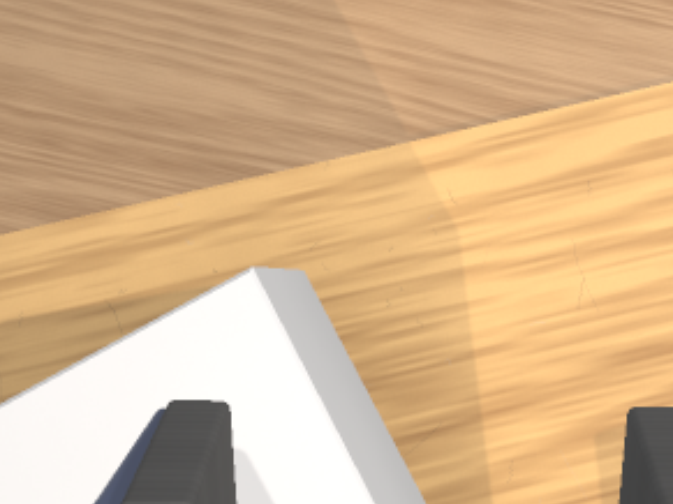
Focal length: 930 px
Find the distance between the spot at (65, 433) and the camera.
192 mm, roughly.
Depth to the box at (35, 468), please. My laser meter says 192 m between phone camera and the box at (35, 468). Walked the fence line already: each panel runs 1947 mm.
About 192 mm, going by the photo. Is 192 m a typo?
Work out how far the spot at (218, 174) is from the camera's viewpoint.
Depth: 272 mm.
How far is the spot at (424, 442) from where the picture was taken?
I'd estimate 262 mm.
